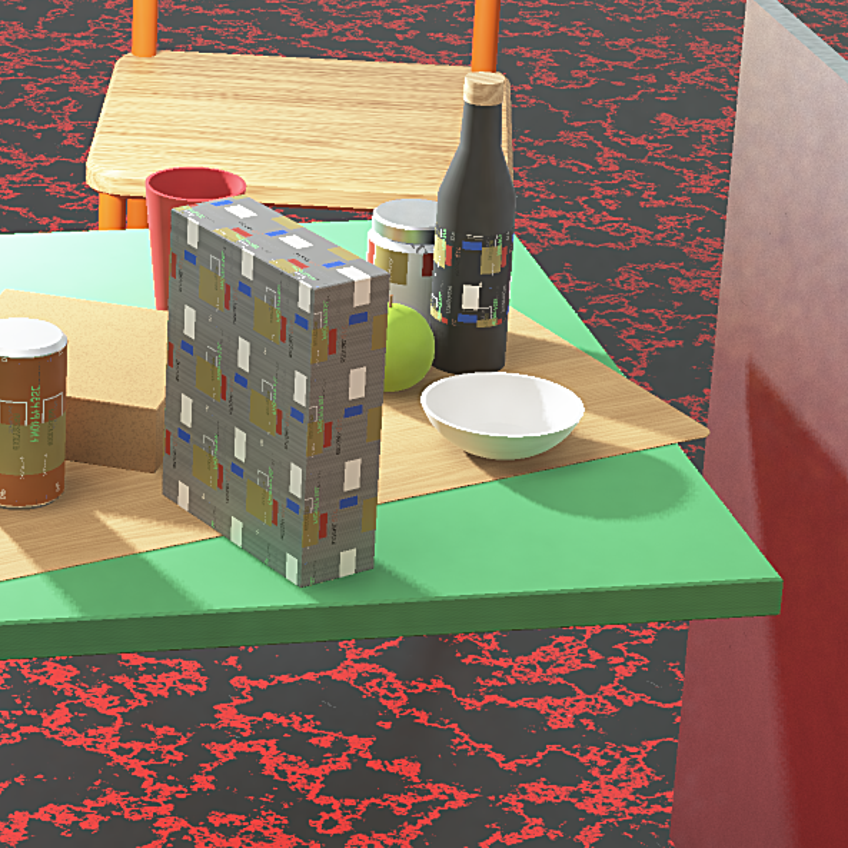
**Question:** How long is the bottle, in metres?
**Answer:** 0.23 metres

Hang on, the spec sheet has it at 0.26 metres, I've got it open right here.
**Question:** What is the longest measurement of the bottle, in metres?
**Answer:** 0.26 metres

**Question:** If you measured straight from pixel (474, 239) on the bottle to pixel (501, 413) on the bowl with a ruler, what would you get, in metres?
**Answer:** 0.16 metres

